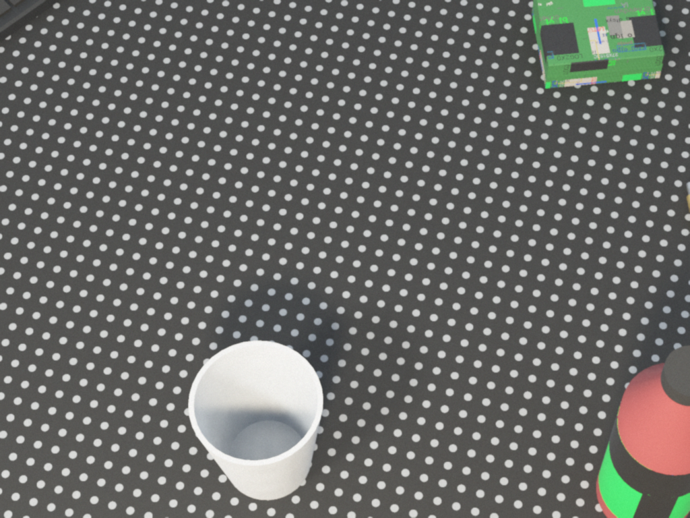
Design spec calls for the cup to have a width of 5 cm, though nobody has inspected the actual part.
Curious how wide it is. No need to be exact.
8 cm
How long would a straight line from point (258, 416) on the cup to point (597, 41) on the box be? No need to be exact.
37 cm
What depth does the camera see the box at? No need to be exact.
112 cm
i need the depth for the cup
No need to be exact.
101 cm
